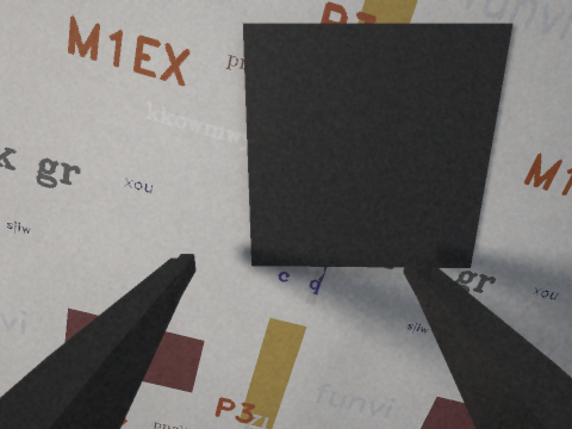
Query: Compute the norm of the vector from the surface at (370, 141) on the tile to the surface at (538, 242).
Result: 0.083 m.
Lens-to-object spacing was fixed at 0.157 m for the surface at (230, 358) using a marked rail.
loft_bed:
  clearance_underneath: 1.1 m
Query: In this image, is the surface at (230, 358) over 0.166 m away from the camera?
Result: No.
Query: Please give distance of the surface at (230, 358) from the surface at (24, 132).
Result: 0.117 m.
